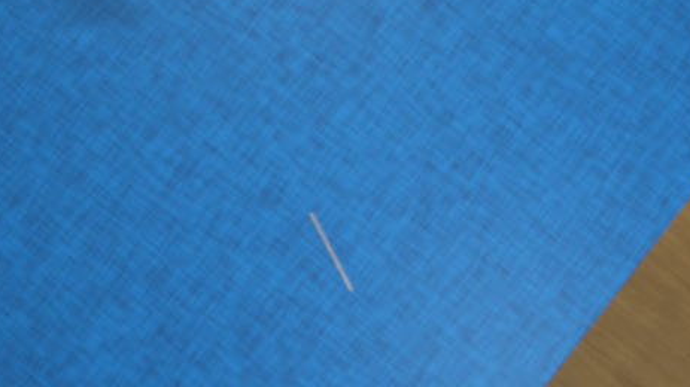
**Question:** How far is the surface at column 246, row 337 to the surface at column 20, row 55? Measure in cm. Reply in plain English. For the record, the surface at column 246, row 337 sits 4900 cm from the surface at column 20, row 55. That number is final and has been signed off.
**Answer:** That 4900 cm doesn't fit this picture. I'd estimate 27 cm.

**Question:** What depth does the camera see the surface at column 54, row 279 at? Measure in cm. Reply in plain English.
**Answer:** Estimated at 44.1 cm.

